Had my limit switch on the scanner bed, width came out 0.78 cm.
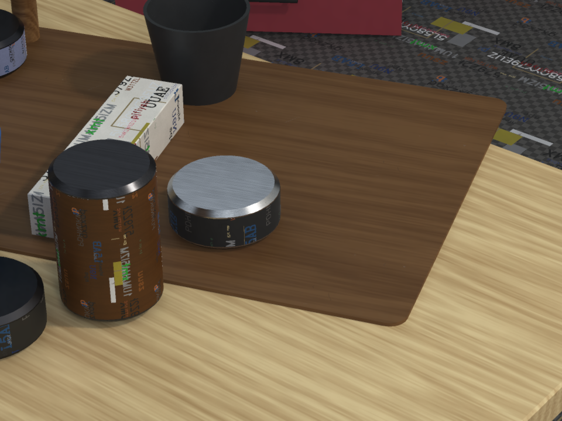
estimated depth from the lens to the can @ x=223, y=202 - 127 cm
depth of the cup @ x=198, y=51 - 142 cm
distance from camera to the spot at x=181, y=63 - 144 cm
